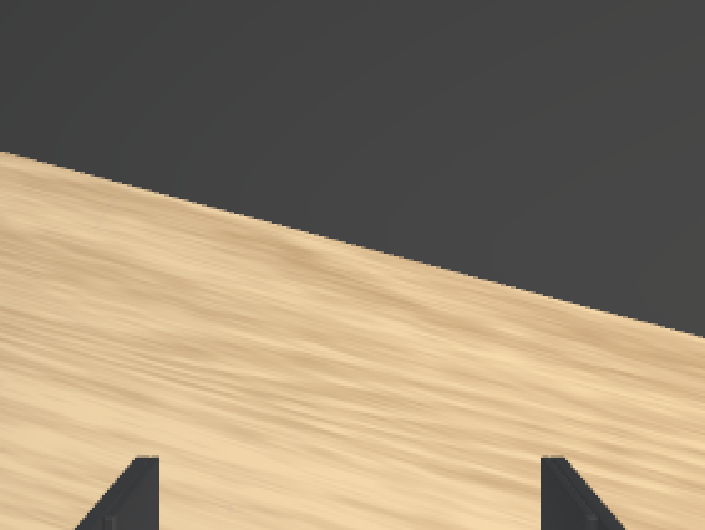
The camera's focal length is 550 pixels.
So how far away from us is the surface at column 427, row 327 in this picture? Approximately 0.229 m.
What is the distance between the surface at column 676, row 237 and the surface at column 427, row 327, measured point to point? Straight line: 0.115 m.
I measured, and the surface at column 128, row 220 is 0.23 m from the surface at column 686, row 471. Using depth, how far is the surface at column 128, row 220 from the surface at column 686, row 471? 0.23 m, going by the figure you gave.
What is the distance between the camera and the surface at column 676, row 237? The camera is 0.226 m from the surface at column 676, row 237.
